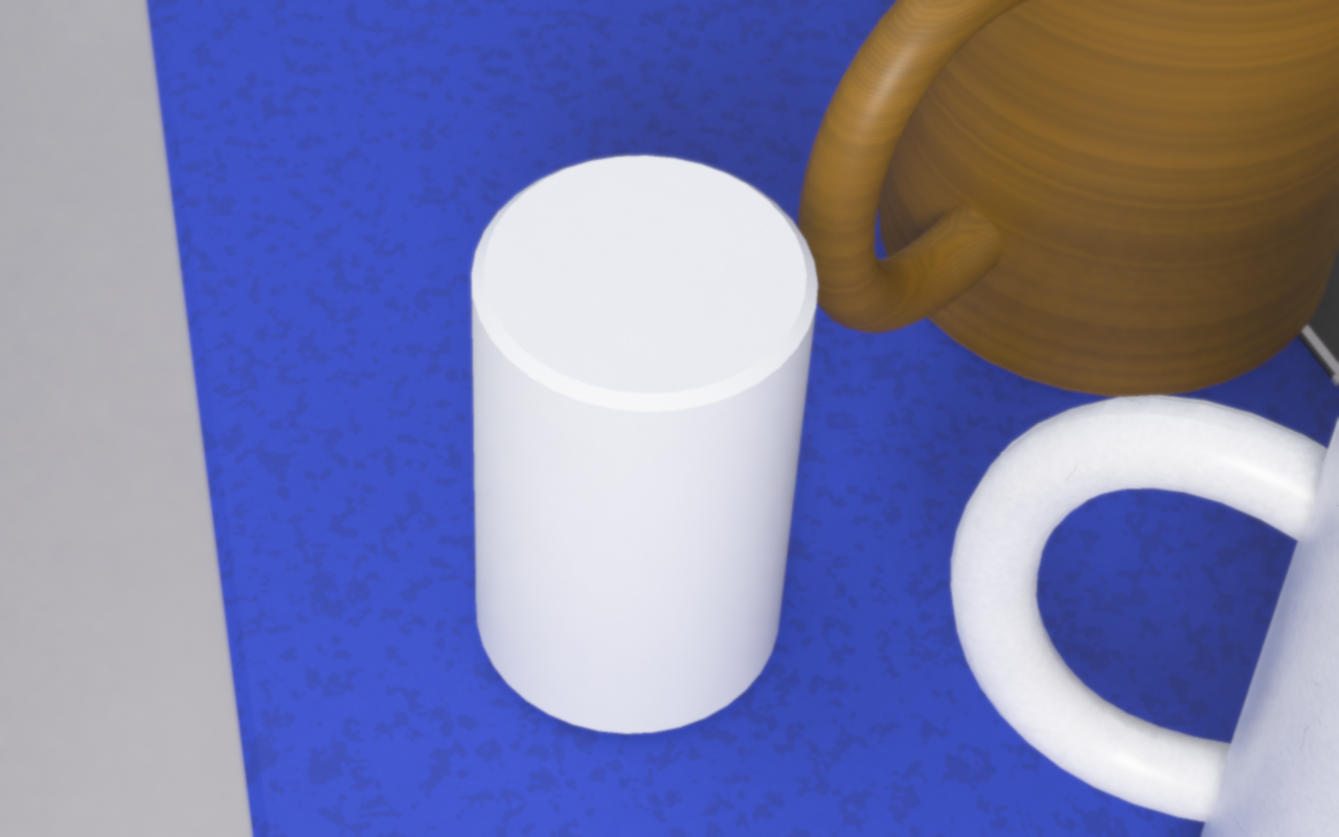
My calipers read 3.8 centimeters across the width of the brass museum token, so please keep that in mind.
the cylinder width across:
4 centimeters.
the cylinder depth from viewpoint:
34 centimeters.
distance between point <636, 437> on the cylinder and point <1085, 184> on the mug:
9 centimeters.
